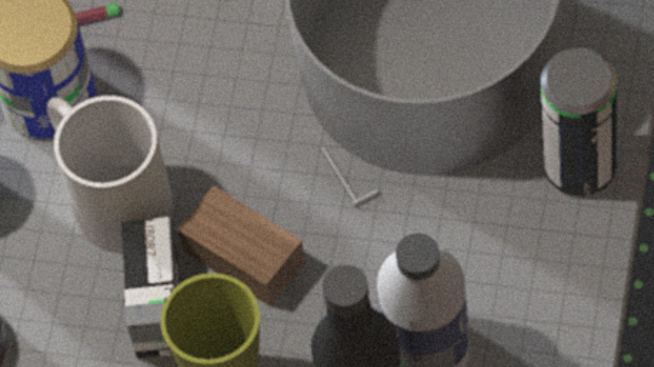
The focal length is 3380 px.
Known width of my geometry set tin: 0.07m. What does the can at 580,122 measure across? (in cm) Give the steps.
Distance from the camera ~ 240.0 cm
Opposite edges: (543, 122), (616, 122)
Size in pixels = 616 - 543 = 73 px
True size = distance from the camera * size in pixels / focal length = 240.0 * 73 / 3380 = 5.2 cm
